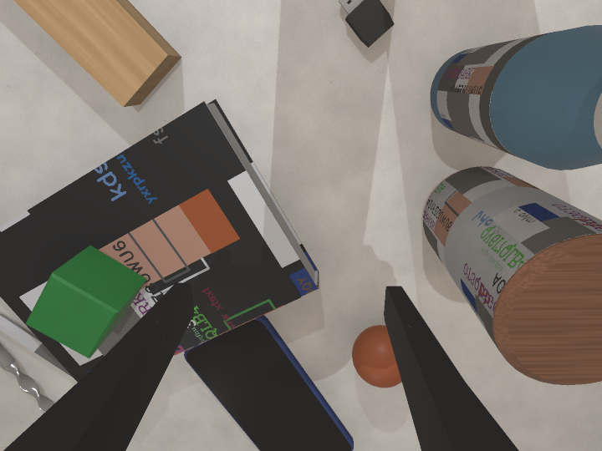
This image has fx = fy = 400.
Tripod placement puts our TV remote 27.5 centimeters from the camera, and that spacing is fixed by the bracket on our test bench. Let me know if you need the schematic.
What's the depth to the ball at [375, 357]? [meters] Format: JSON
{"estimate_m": 0.258}
